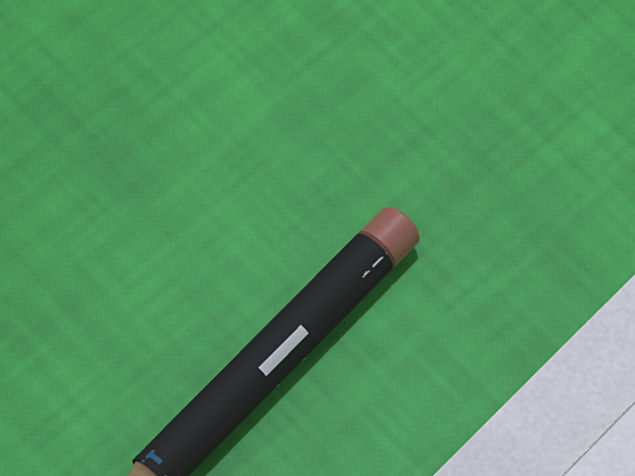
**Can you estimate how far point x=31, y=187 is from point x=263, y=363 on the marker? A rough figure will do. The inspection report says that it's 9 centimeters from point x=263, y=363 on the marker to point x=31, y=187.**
9 centimeters

